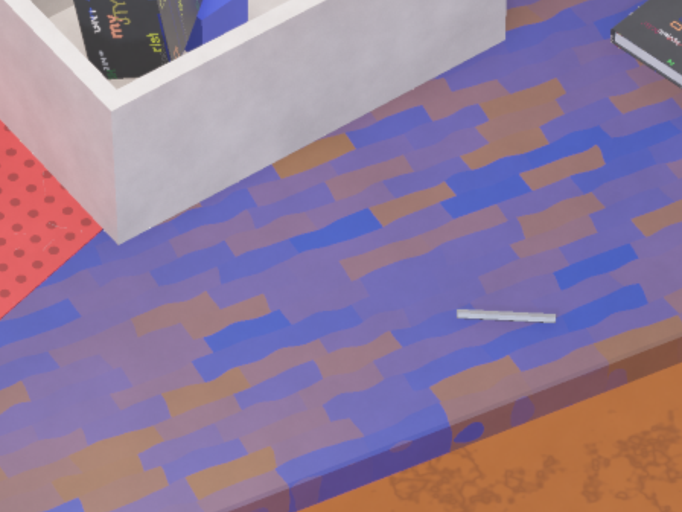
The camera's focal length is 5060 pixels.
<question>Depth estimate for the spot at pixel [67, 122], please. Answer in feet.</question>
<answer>10.2</answer>
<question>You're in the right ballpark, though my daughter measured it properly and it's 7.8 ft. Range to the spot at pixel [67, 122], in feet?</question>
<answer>7.8</answer>
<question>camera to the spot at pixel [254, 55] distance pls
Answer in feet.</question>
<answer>7.8</answer>
